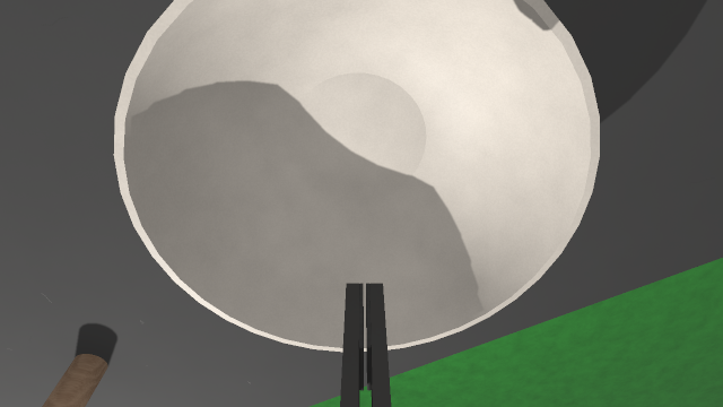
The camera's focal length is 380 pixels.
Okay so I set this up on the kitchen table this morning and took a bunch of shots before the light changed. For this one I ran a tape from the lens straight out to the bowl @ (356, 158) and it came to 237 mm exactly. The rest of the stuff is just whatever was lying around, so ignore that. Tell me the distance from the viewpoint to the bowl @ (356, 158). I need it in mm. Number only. 237
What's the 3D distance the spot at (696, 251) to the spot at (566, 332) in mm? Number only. 1885
